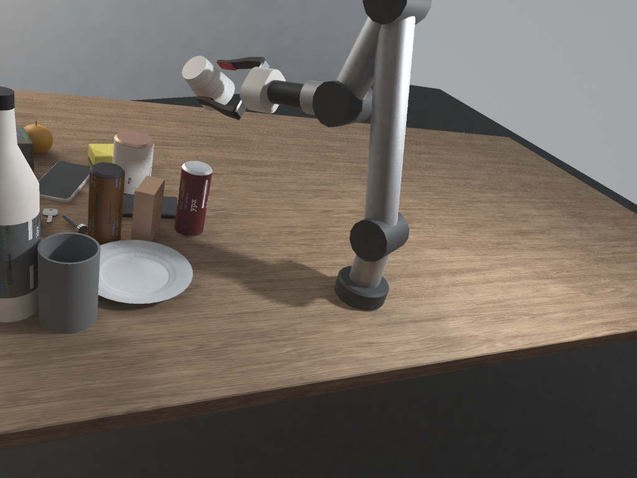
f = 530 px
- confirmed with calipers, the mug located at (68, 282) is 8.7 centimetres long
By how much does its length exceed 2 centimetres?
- 6.7 centimetres
